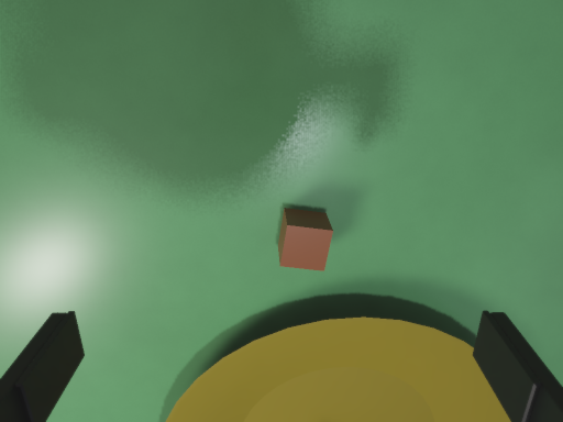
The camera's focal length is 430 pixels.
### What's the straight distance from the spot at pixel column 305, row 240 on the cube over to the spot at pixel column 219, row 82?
3.4 in

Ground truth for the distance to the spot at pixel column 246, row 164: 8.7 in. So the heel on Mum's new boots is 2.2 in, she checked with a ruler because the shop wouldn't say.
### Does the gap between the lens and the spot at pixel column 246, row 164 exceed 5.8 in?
Yes

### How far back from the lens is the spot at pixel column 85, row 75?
7.9 in

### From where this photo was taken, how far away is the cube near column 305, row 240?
8.4 in

